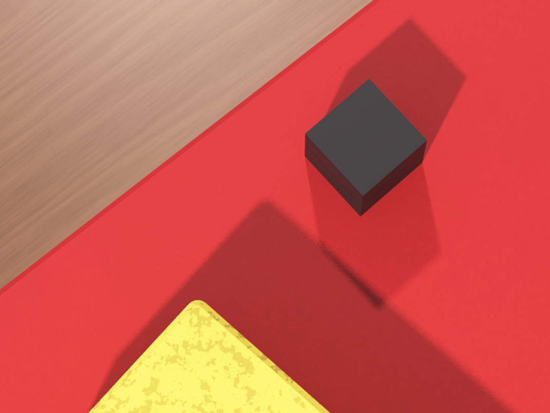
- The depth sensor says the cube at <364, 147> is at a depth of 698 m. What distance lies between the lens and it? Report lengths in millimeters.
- That 698 m doesn't fit this picture. I'd estimate 698 millimeters.
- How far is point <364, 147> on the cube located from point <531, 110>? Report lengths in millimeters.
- 61 millimeters
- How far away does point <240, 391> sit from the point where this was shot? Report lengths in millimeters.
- 667 millimeters
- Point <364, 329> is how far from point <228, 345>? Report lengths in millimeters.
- 58 millimeters
